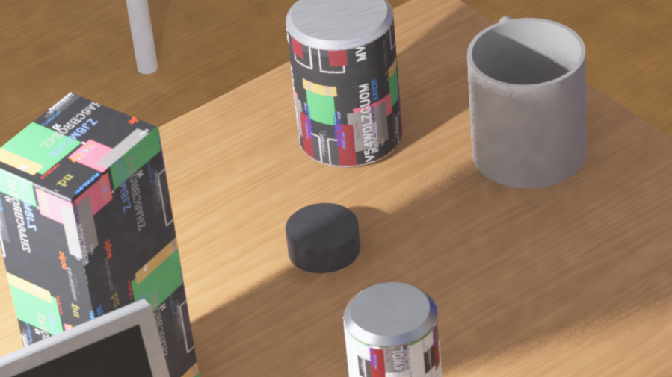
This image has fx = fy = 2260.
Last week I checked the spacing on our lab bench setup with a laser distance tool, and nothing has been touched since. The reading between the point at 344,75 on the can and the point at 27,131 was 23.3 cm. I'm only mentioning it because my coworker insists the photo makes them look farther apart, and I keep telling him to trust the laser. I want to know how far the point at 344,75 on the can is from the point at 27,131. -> I get 23.3 cm.
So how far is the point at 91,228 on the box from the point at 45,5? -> It comes to 151 cm.
